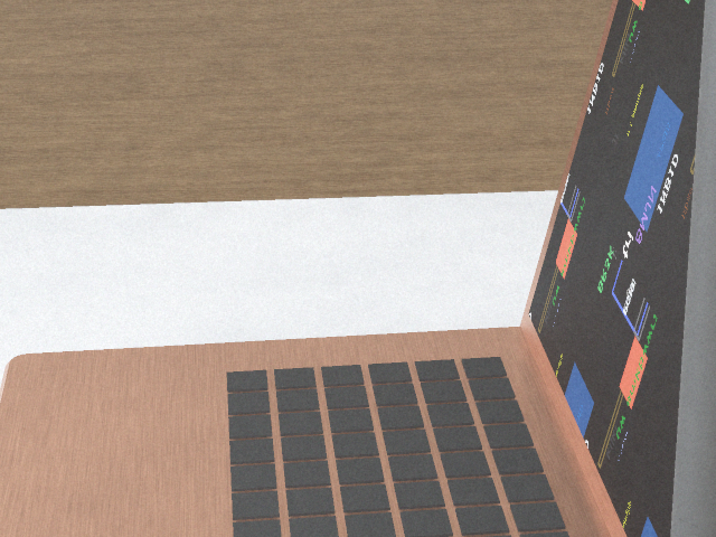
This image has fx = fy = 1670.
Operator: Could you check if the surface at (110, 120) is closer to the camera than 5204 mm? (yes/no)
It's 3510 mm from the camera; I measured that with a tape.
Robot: yes
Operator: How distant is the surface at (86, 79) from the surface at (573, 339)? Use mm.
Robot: 3181 mm
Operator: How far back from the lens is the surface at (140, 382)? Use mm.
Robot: 756 mm
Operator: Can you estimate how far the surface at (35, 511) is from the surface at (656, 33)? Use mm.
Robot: 313 mm
